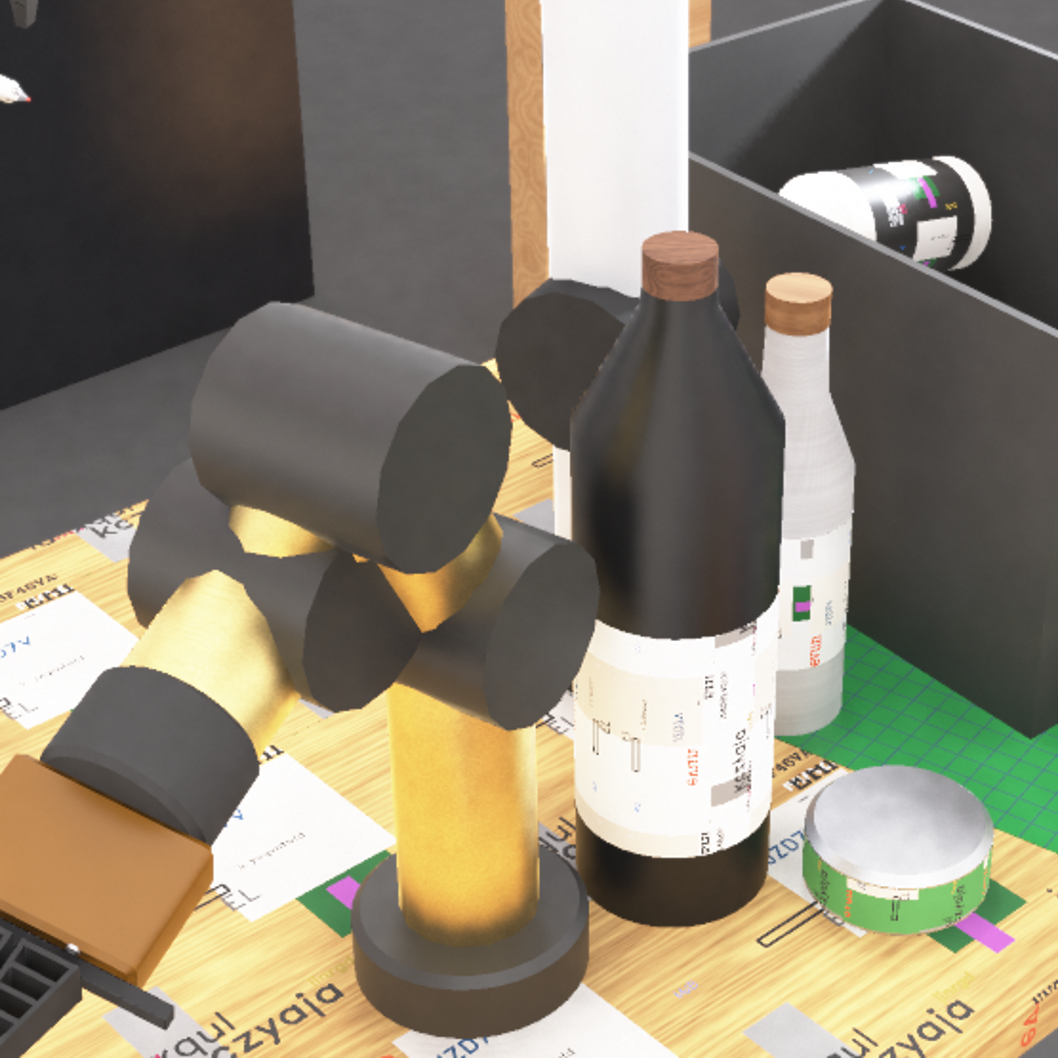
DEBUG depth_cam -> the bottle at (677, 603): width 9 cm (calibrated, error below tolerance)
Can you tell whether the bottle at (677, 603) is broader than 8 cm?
Yep.
